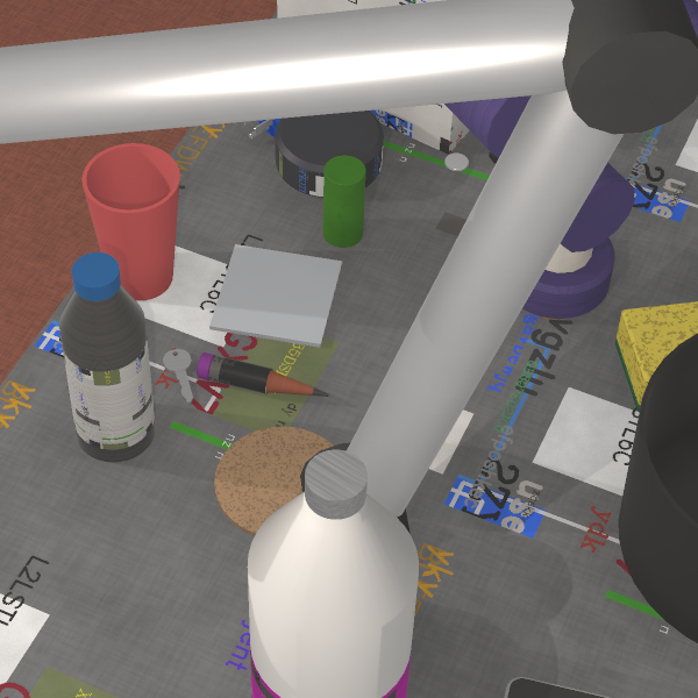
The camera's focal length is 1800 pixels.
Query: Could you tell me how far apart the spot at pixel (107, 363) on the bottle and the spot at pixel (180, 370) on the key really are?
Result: 13.8 cm
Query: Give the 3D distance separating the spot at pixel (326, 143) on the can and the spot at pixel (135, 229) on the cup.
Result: 20.2 cm
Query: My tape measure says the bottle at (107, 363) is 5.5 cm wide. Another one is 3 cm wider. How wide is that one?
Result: 8.5 cm
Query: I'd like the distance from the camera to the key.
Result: 128.6 cm
